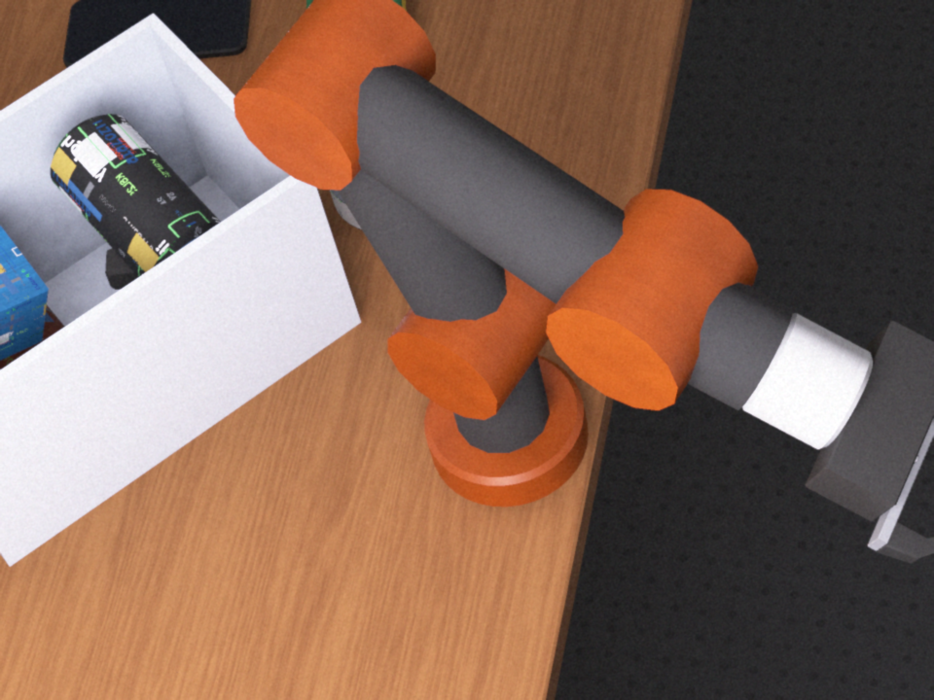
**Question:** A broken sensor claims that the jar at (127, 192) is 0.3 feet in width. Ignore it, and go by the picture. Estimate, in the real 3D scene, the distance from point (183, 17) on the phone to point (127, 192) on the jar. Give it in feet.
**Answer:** Estimated: 1.1 feet.

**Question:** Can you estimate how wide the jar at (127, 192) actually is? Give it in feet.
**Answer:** About 0.2 feet.

